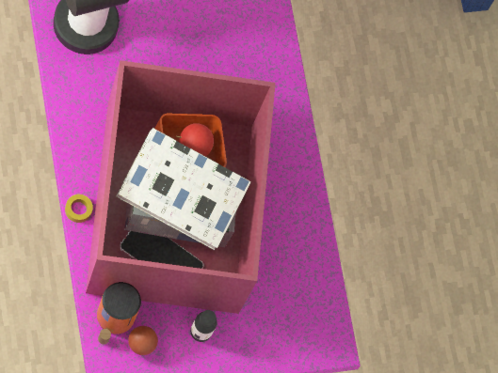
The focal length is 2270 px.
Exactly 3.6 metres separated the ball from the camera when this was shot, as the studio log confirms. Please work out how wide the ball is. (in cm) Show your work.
Distance from the camera = 360.0 cm, as given
Edge pixels: (132, 350), (152, 330)
Span in the image = sqrt((152 - 132)^2 + (350 - 330)^2) = 28 px
Physical span = distance from the camera * span in the image / focal length = 360.0 * 28 / 2270 = 4.4 cm
